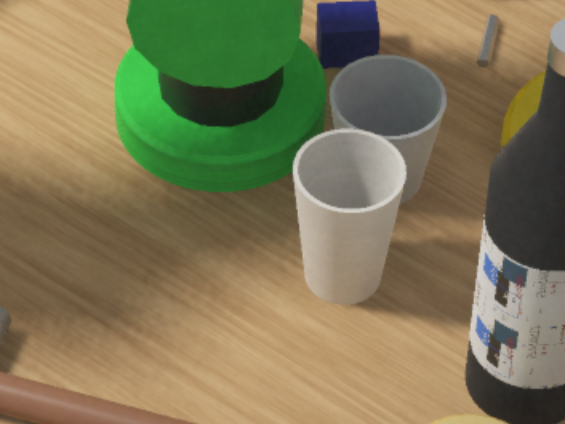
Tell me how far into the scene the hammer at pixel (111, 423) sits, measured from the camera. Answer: about 1.53 metres
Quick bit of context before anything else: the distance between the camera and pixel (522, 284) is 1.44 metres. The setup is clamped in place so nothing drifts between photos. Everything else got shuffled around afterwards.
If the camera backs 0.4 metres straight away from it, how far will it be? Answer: 1.84 metres
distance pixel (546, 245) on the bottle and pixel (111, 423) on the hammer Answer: about 0.28 metres
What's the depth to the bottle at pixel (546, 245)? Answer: about 1.41 metres
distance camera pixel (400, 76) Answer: about 1.64 metres
